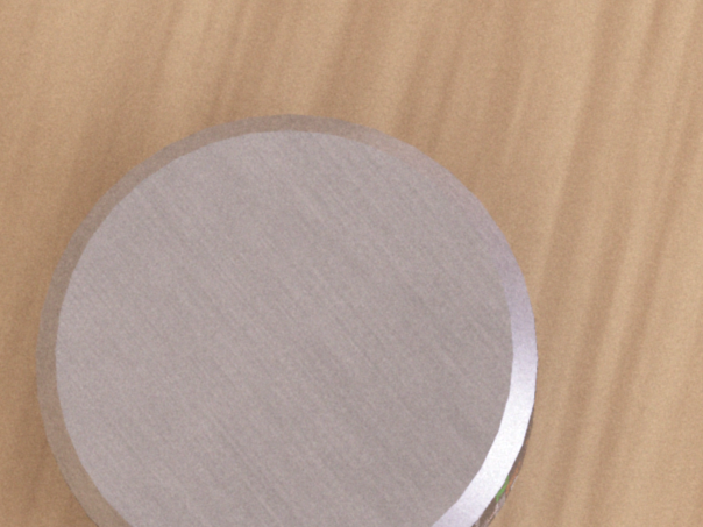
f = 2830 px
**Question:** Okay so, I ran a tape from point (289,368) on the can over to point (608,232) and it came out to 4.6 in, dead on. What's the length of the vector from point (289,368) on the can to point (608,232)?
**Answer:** I get 4.6 in.

